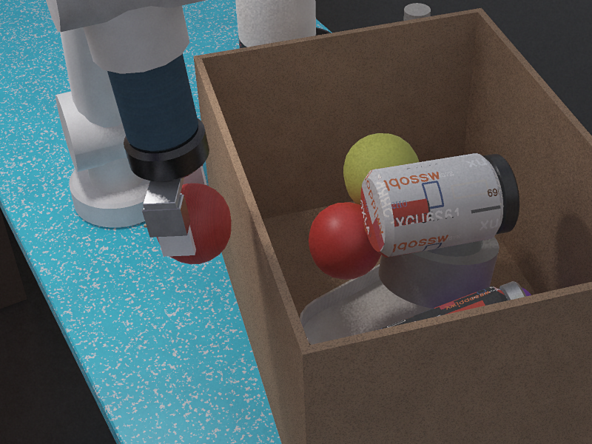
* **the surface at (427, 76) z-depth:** 103 cm
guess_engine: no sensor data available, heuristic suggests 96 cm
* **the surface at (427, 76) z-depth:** 103 cm
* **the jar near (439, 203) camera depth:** 80 cm
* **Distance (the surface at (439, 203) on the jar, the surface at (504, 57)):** 23 cm
